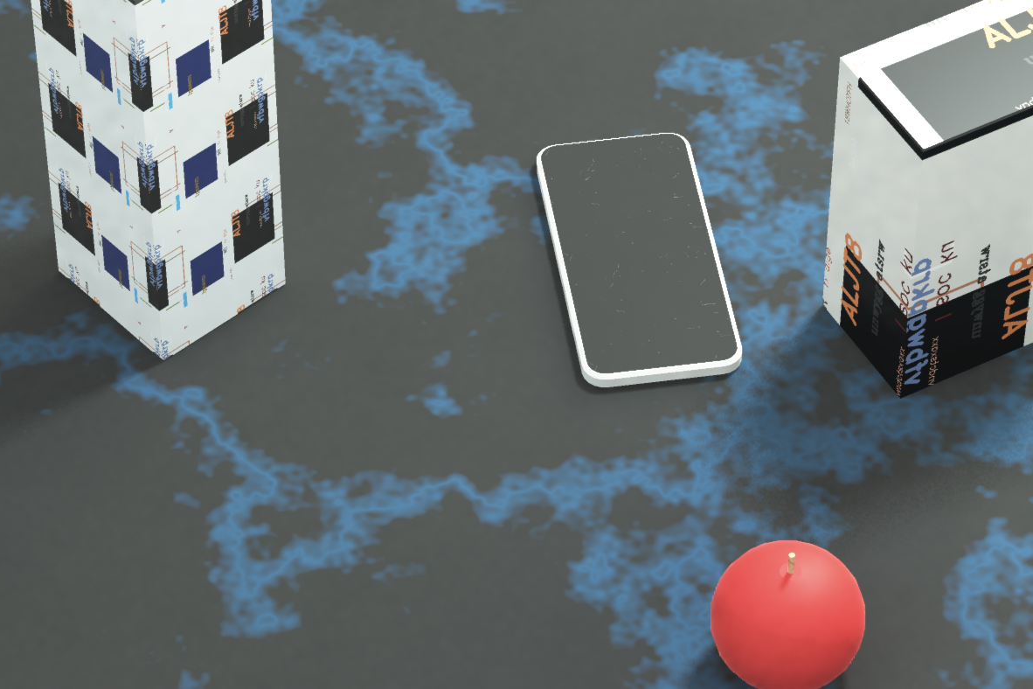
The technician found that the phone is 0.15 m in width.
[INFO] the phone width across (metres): 0.15
